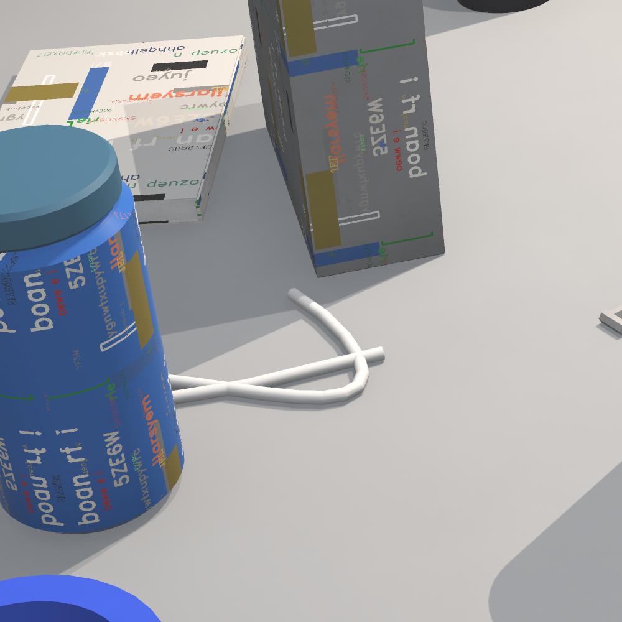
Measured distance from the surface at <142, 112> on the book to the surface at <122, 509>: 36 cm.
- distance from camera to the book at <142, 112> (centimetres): 103.6
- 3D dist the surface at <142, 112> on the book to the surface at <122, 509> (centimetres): 36
